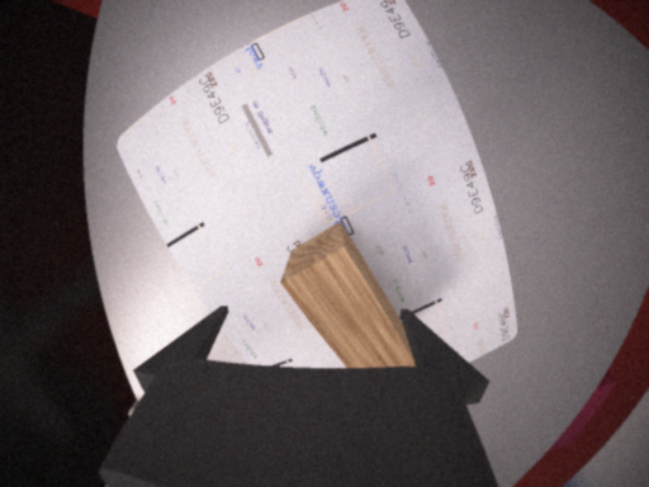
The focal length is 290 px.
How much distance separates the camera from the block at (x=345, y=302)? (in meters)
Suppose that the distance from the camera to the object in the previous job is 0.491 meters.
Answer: 0.201 meters
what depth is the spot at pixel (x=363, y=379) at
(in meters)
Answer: 0.084 meters
